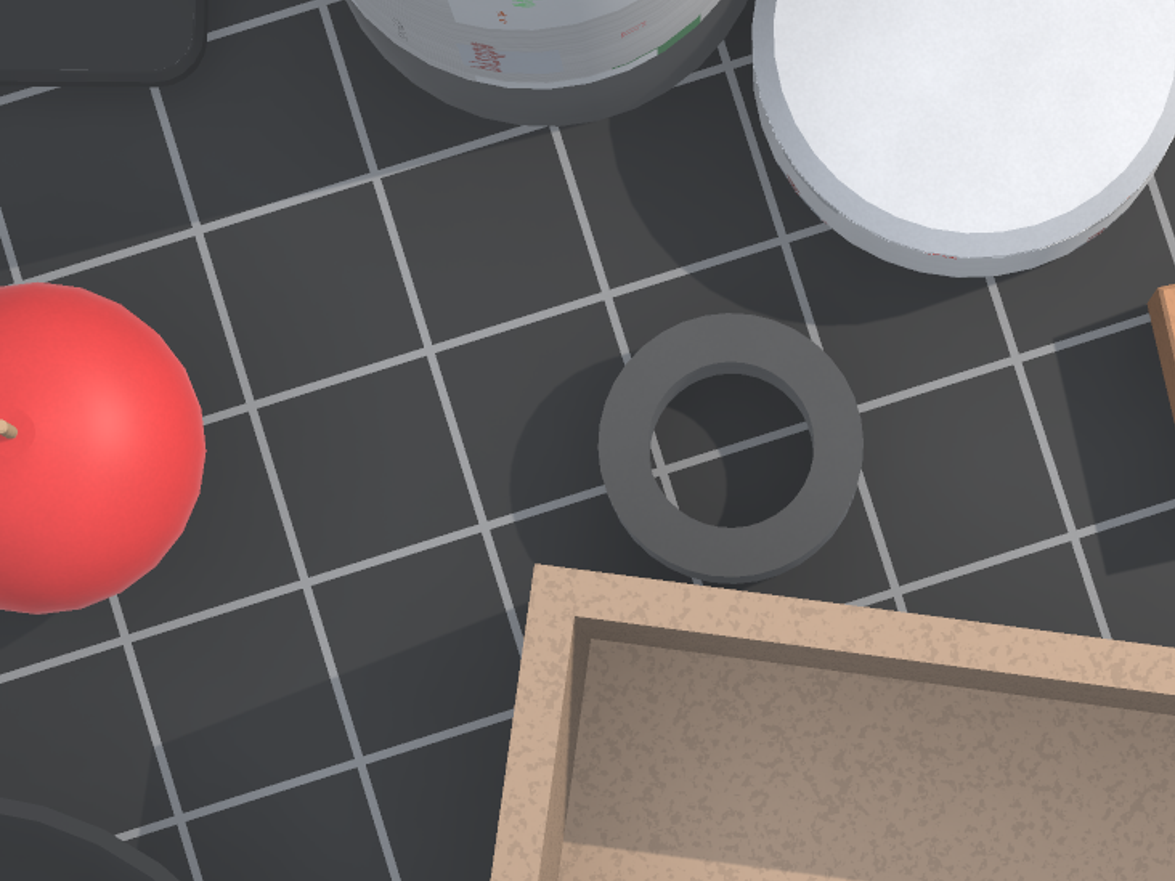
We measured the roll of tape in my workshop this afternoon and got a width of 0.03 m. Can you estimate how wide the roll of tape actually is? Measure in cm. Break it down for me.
True span = 3.0 cm (as stated)
So the width is 3.0 cm.
